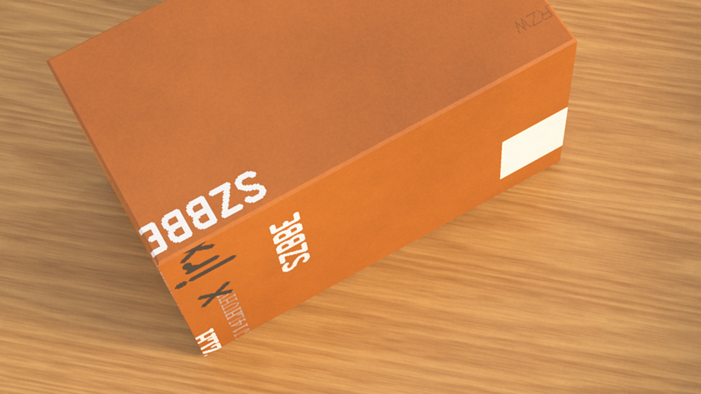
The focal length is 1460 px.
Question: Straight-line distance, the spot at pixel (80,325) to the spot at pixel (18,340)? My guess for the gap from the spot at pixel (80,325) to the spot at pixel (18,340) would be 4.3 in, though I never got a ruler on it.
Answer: roughly 0.7 in

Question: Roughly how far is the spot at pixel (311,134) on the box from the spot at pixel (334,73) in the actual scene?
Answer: Approximately 0.7 in.

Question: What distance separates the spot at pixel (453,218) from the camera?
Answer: Estimated at 16.8 in.

